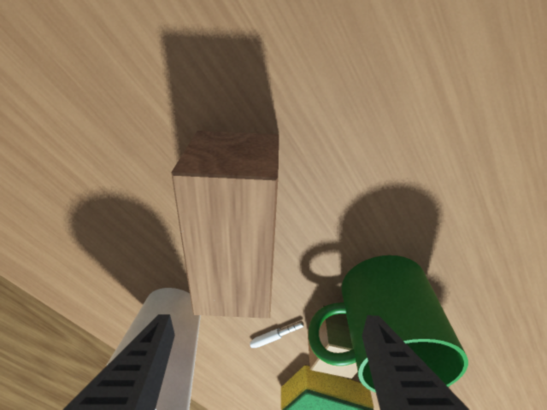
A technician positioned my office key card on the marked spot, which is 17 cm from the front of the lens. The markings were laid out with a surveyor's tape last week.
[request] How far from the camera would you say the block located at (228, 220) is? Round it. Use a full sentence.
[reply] The distance between the lens and the block located at (228, 220) is 19 cm.
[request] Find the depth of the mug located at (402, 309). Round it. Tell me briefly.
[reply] The depth of the mug located at (402, 309) is 24 cm.
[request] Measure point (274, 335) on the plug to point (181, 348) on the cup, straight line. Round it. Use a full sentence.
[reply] Measured point to point, point (274, 335) on the plug and point (181, 348) on the cup are 11 cm apart.
